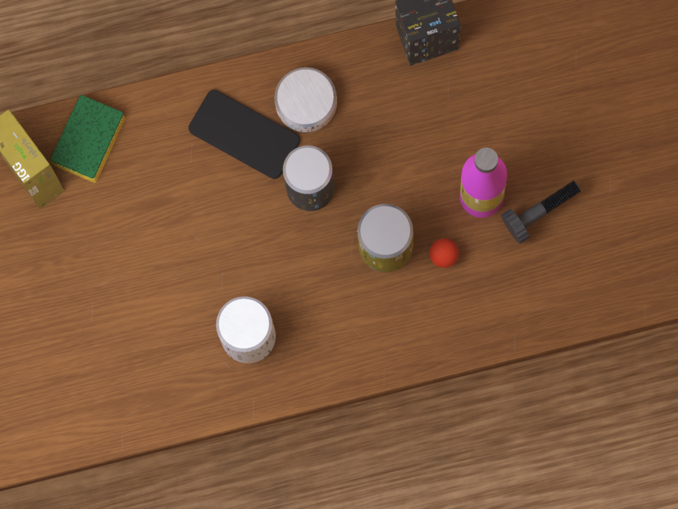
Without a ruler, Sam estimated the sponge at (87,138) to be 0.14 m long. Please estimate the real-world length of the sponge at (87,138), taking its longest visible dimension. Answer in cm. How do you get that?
Depth: about 389.1 cm
Edges: (72, 173), (103, 104)
Span in the image = sqrt((103 - 72)^2 + (173 - 104)^2) = 76 px
Focal length: about 2850 px
Real span = depth * span in the image / focal length = 389.1 * 76 / 2850 = 10.4 cm
